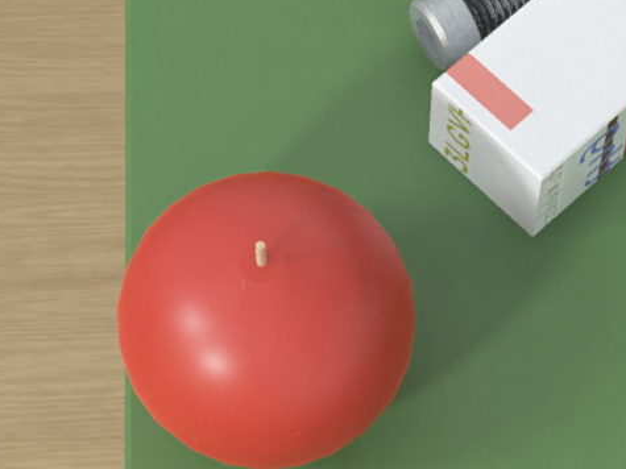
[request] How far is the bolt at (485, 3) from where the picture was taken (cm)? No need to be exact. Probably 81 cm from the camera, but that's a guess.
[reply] 73
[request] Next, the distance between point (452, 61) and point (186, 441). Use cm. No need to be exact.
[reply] 15
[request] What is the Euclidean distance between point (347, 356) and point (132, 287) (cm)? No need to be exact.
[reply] 6
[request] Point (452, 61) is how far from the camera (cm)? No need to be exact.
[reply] 72
